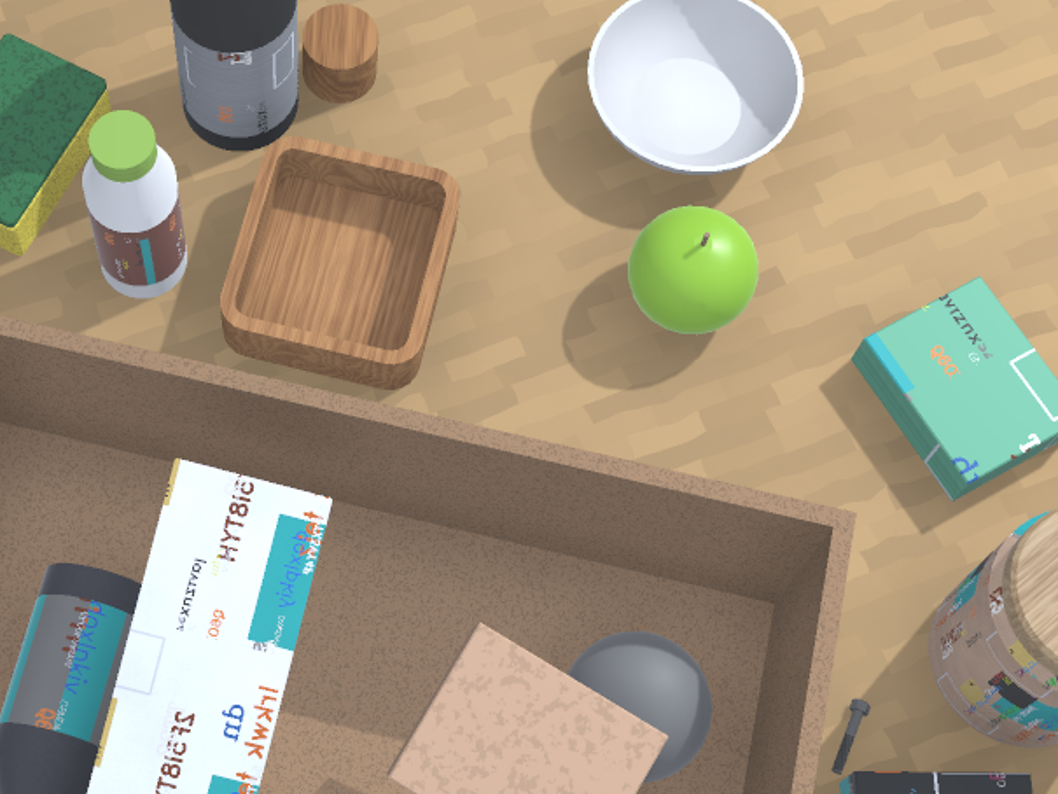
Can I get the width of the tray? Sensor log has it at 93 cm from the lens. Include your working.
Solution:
Depth ~ 93.0 cm (given)
Endpoints: (239, 236), (439, 286)
Apparent size = sqrt((439 - 239)**2 + (286 - 236)**2) = 206 px
Focal length ~ 2010 px
True size = depth * apparent size / focal length = 93.0 * 206 / 2010 = 9.5 cm
